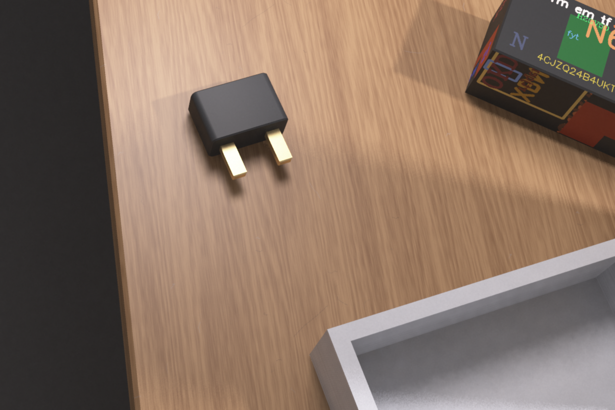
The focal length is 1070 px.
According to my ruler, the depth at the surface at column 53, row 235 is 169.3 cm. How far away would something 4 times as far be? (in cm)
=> That would be 677.2 cm.
